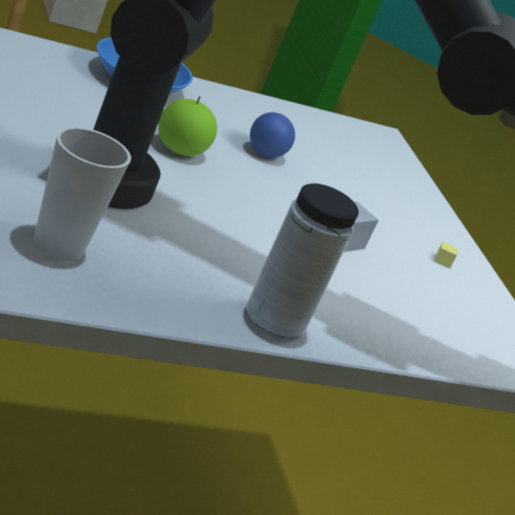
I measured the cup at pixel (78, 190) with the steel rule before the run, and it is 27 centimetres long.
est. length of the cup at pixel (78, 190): 27 centimetres.
